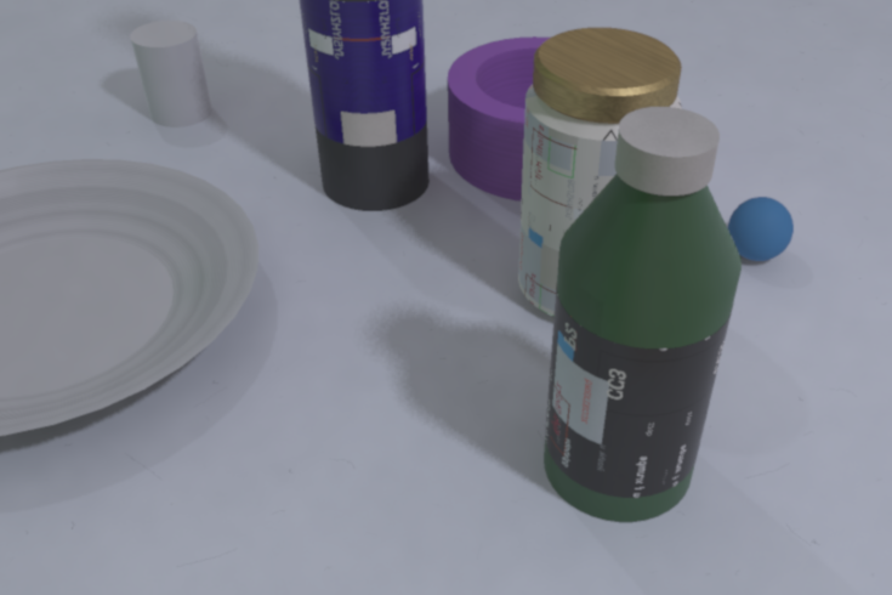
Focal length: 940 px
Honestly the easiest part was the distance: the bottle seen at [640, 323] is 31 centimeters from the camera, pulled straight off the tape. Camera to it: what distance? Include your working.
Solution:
Distance = 31.0 cm (as stated)
Answer: 31.0 cm
